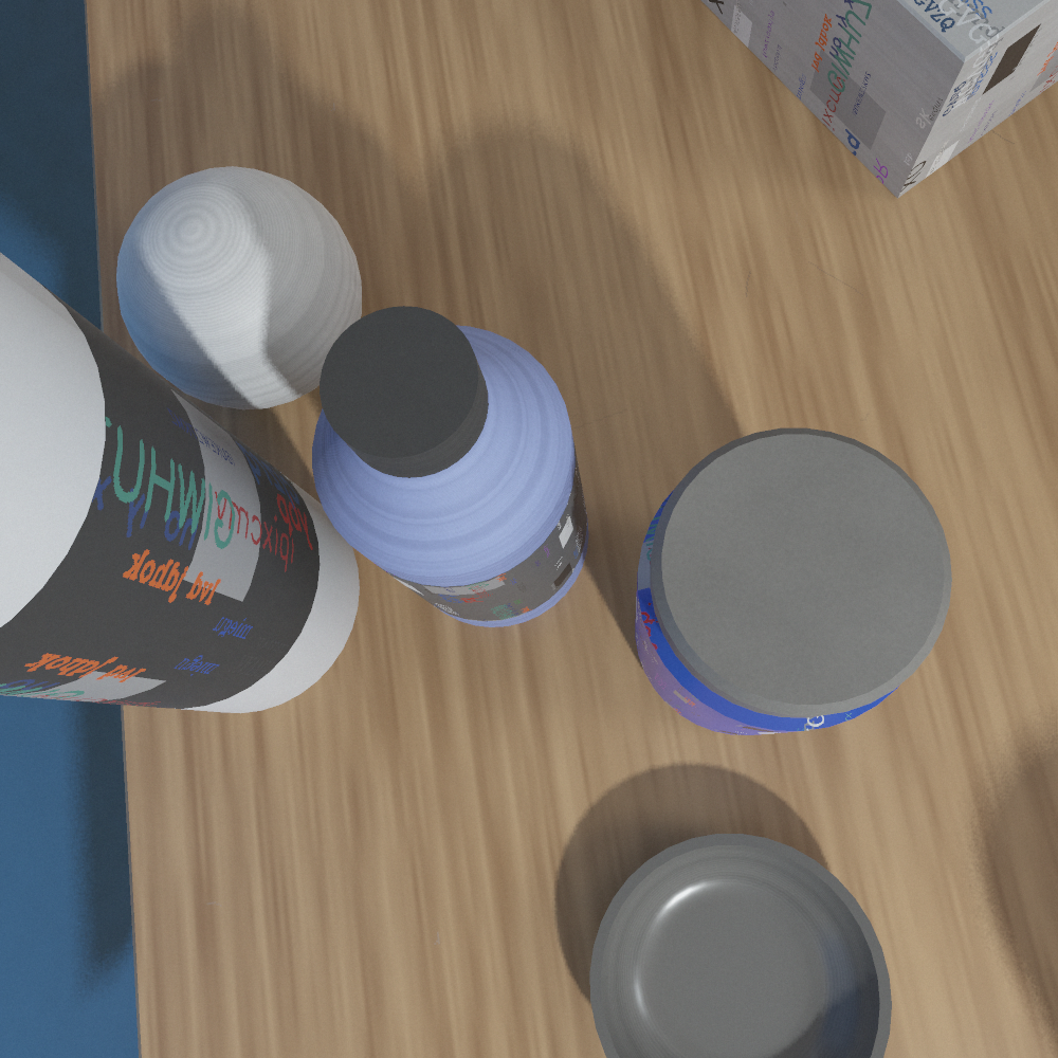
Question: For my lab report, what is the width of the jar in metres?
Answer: 0.061

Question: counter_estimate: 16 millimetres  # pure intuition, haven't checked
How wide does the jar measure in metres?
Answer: 0.061

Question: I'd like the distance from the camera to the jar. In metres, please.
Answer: 0.177

